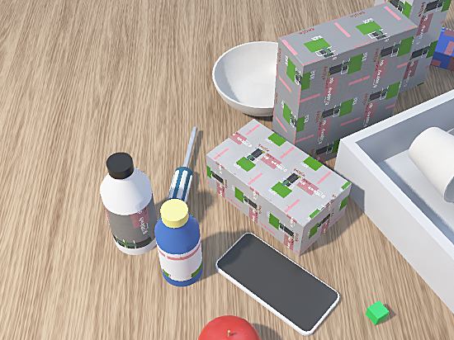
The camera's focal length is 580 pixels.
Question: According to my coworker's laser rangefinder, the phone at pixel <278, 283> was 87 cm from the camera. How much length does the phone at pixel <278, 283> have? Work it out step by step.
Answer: Distance ~ 87.0 cm (from the question)
Edges: (231, 247), (324, 316)
Size in the image = sqrt((324 - 231)**2 + (316 - 247)**2) = 116 px
Actual size = distance * size in the image / focal length = 87.0 * 116 / 580 = 17.4 cm
